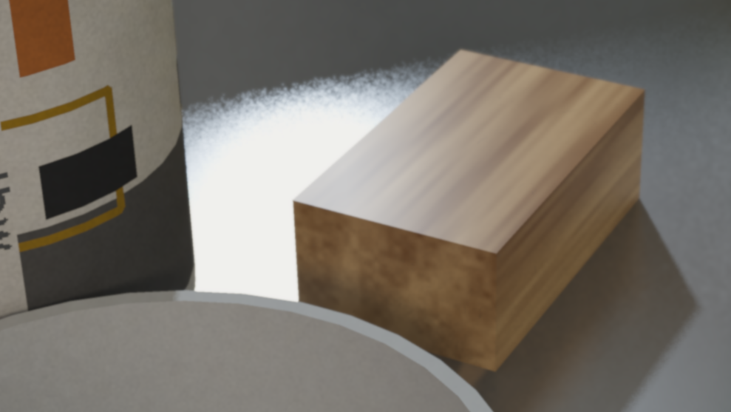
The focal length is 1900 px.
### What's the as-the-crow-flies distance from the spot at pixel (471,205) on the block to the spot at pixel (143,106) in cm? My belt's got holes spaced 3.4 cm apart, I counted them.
Around 5.9 cm, point to point.

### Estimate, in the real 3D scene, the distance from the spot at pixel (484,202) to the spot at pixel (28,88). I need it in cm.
roughly 8.3 cm

